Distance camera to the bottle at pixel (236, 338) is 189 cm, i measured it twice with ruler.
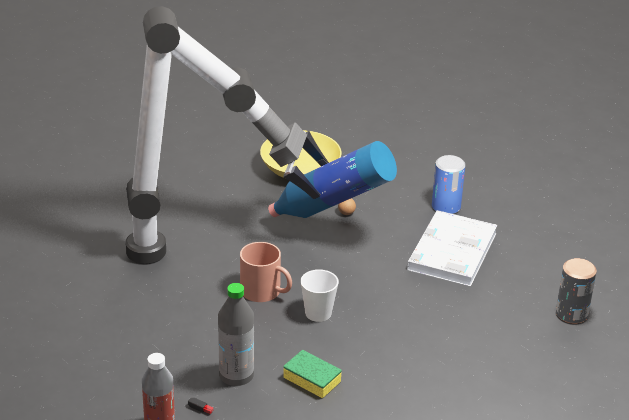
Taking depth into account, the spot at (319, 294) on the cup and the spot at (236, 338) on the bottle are 19 cm apart.
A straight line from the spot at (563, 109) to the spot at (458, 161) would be 42 cm long.
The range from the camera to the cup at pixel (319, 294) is 202 cm.
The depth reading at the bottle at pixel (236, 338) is 189 cm.
